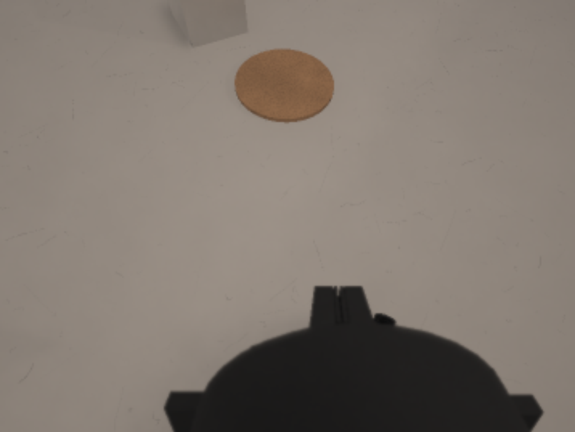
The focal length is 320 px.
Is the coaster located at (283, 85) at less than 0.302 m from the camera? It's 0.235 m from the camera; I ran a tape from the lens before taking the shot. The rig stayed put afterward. Yes
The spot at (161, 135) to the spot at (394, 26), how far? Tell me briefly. 0.207 m
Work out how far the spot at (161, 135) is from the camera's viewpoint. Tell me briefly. 0.216 m from the camera.
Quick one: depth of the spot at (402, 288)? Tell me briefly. The depth is 0.166 m.
